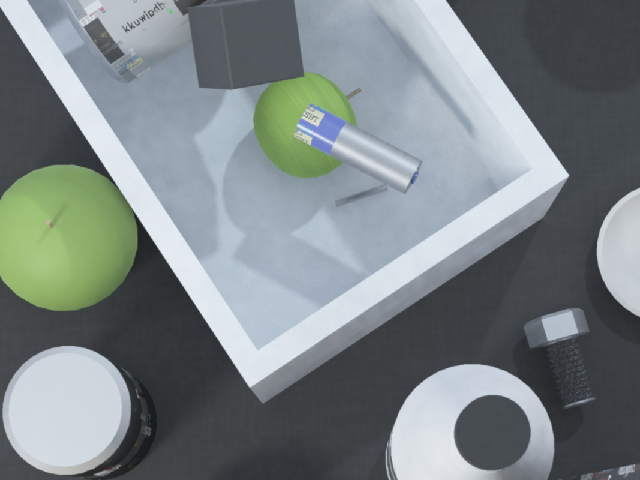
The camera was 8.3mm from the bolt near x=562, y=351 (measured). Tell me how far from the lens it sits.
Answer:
Roughly 946mm. The 8.3mm figure must have the wrong number or unit.
